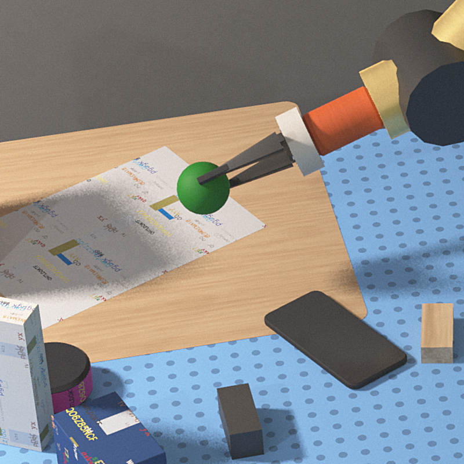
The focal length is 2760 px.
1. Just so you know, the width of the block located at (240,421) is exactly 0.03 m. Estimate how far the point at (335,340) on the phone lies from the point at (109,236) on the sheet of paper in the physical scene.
around 0.27 m
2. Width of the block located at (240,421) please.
0.03 m
